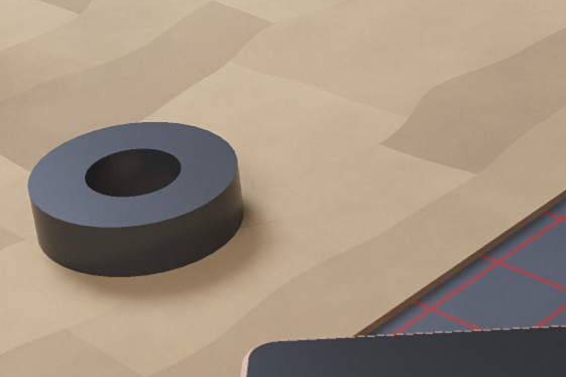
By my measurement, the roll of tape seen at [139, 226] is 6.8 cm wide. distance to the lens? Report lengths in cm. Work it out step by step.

True size = 6.8 cm (given)
Edges: (33, 216), (239, 182)
Size in the image = √((239 - 33)² + (216 - 182)²) = 209 px
Focal length ≈ 2160 px
Depth = focal length · true size / size in the image = 2160 · 6.8 / 209 = 70.3 cm
